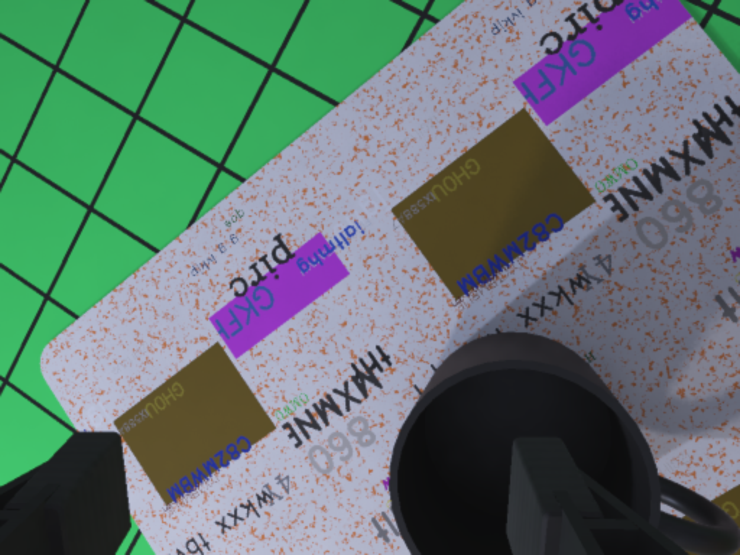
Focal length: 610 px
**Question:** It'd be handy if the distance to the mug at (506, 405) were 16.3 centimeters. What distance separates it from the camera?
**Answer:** 27.8 centimeters

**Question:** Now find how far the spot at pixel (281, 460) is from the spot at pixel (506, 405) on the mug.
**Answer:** 11.5 centimeters

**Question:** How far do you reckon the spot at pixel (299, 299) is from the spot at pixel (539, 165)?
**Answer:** 12.9 centimeters

